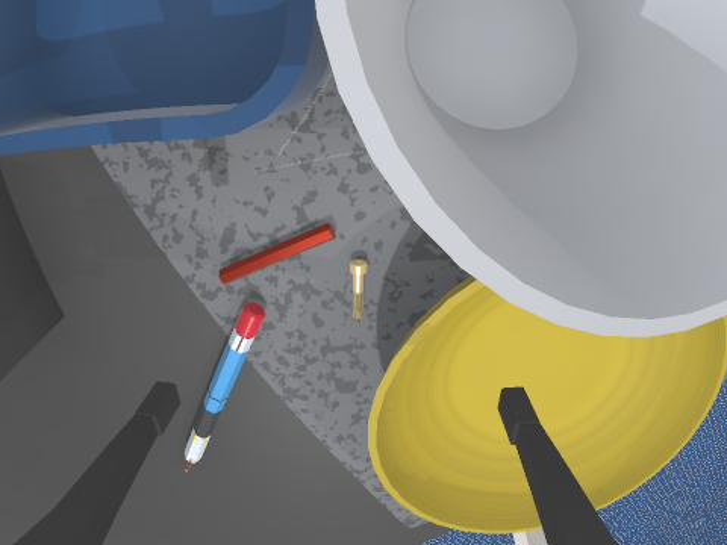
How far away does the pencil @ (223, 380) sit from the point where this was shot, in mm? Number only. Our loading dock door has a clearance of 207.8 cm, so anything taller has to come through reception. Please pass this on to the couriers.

175

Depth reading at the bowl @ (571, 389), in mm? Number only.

180

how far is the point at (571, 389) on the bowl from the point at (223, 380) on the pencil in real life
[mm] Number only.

156

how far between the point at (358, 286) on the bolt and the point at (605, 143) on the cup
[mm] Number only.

97

